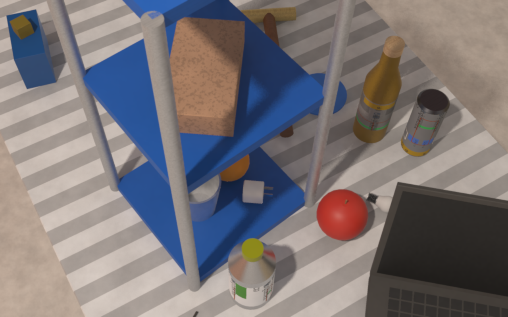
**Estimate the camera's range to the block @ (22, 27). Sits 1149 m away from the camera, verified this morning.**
It looks closer to 1149 mm, so I'd double-check that 1149 m.

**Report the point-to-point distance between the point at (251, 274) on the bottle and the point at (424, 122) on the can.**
394 mm

